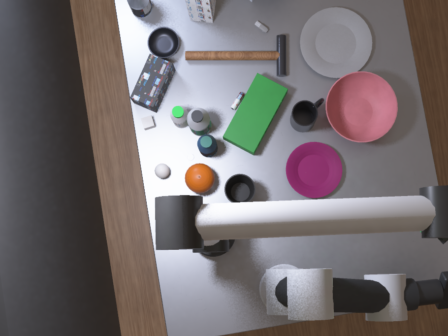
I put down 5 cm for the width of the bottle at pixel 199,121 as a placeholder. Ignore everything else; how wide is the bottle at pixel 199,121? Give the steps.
Depth ≈ 205.4 cm
Edge pixels: (188, 125), (209, 118)
Size in the image = √((209 − 188)² + (125 − 118)²) = 22 px
Focal length ≈ 800 px
Physical size = depth × size in the image ÷ focal length = 205.4 × 22 ÷ 800 = 5.6 cm
